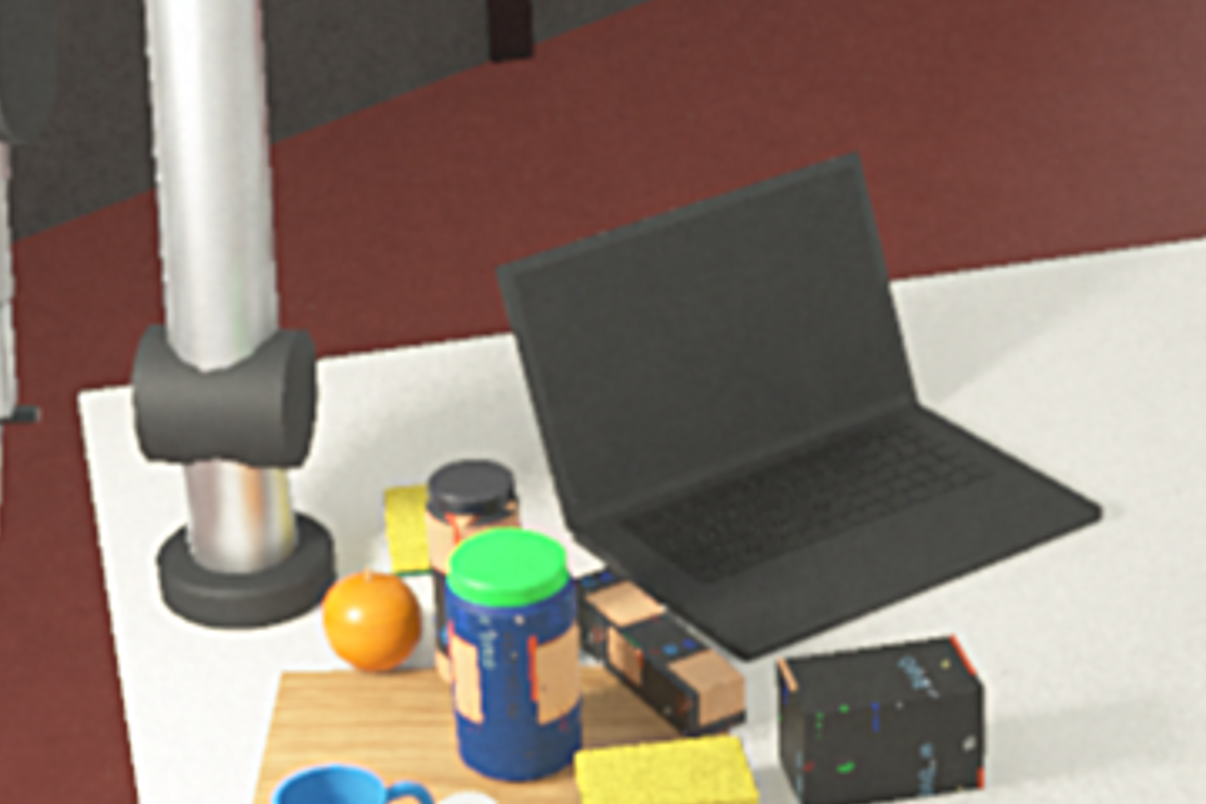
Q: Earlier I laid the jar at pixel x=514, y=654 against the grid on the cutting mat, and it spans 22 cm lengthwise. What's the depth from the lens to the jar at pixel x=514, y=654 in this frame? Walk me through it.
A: Physical span ≈ 22.0 cm (your figure)
Opposite edges: (506, 530), (520, 780)
Span in the image = √((520 - 506)² + (780 - 530)²) = 250 px
Focal length ≈ 3100 px
Distance from the camera = focal length · physical span / span in the image = 3100 · 22.0 / 250 = 272.8 cm
